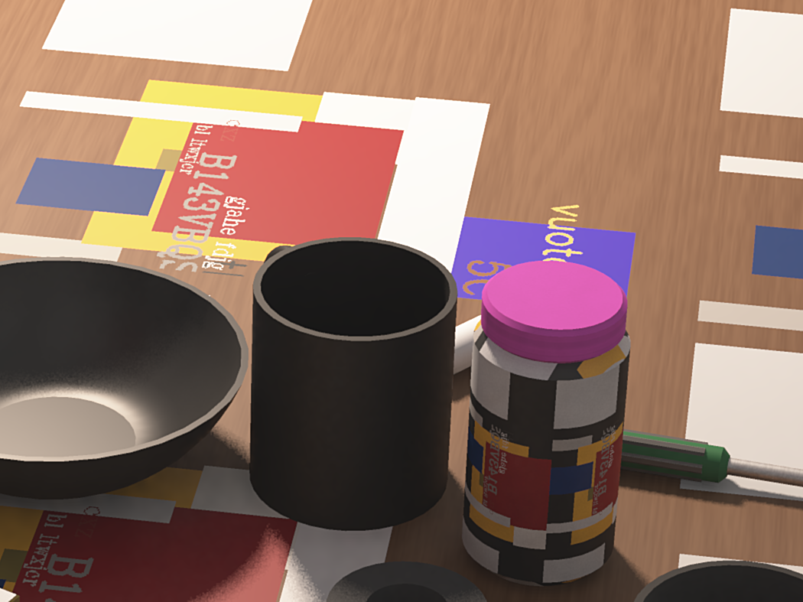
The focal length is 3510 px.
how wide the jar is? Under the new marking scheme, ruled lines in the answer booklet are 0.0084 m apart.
Approx. 0.06 m

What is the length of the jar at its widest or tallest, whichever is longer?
Approx. 0.13 m

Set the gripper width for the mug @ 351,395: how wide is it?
Approx. 0.08 m

